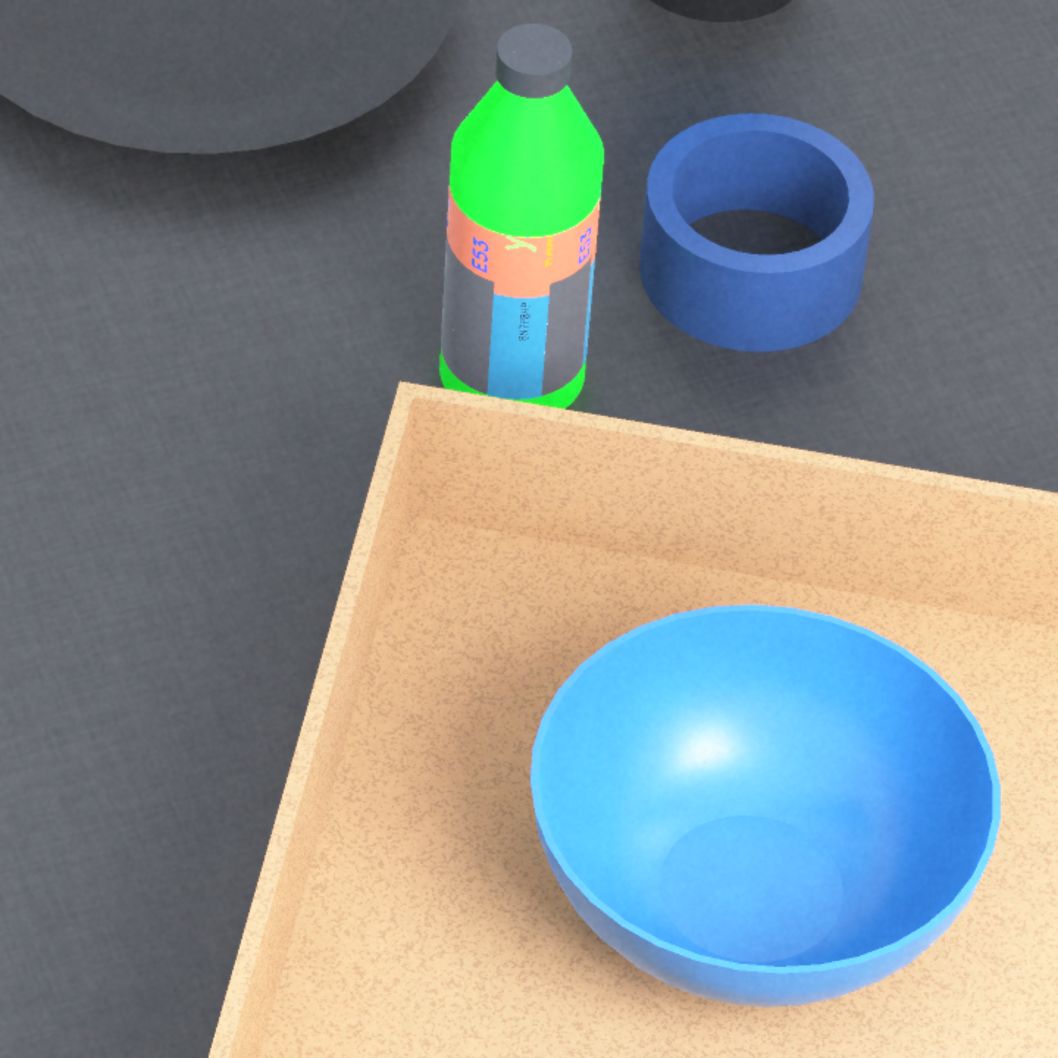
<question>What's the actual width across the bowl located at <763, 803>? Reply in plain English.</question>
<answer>The span of the bowl located at <763, 803> from edge to edge is 18 centimeters.</answer>
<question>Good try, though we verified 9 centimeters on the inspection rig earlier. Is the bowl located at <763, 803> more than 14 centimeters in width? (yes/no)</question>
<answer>No</answer>
